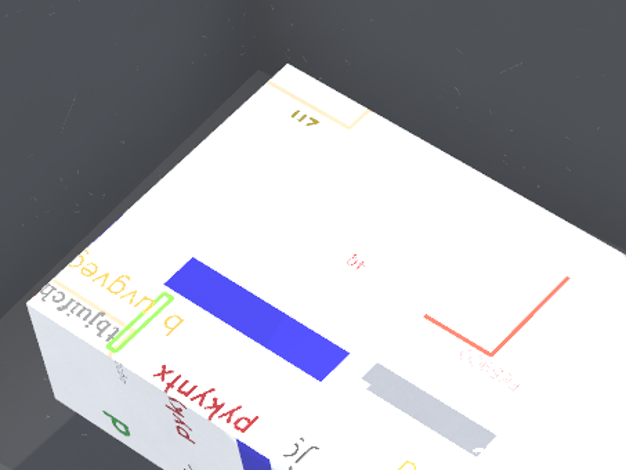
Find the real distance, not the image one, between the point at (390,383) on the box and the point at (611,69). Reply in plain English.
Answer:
roughly 15.3cm
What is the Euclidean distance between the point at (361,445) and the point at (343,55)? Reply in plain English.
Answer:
That's roughly 21.8cm.
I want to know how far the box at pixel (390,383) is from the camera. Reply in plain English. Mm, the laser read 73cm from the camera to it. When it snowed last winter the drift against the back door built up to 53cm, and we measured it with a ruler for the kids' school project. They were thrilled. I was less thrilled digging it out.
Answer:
It's 73cm.
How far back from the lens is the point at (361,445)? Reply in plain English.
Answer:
72.1cm.
